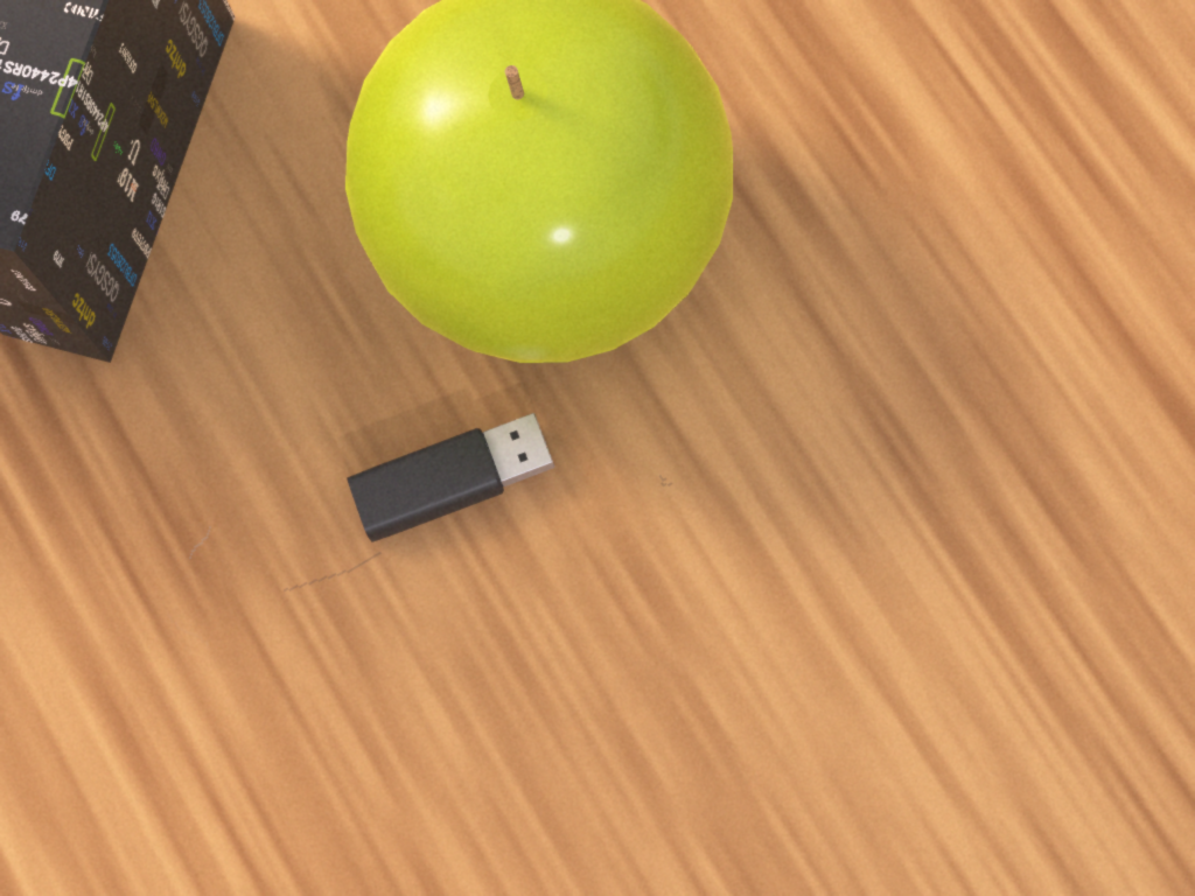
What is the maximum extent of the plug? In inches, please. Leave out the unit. 1.7
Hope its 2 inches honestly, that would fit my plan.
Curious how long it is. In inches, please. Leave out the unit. 1.7
